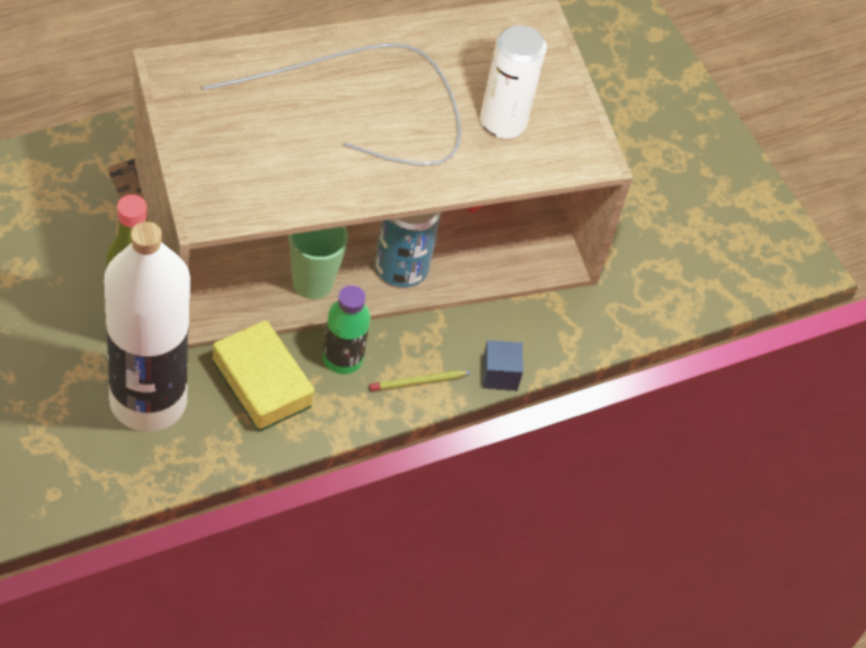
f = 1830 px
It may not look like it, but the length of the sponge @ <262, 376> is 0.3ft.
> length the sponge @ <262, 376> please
0.3ft
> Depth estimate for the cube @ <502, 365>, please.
5.4ft
